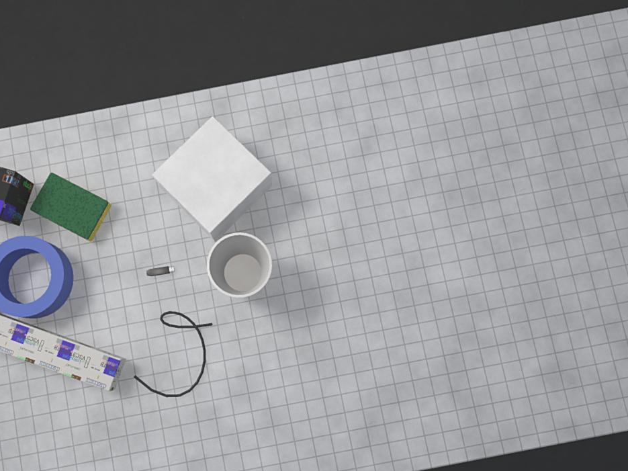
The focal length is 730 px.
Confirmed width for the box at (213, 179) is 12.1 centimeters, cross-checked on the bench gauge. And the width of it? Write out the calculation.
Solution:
True size ≈ 12.1 cm (as stated)
So the width is 12.1 cm.
